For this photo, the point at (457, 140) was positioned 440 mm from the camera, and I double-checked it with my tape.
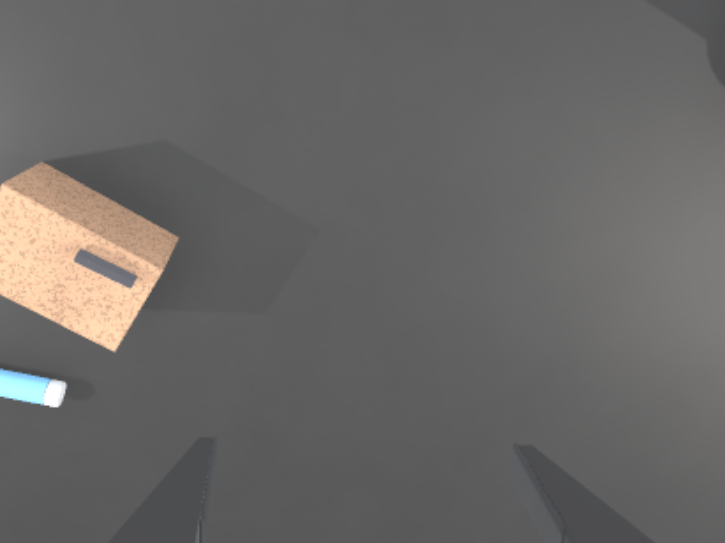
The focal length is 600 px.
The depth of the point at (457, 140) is 440 mm.
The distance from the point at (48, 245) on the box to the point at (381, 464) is 334 mm.
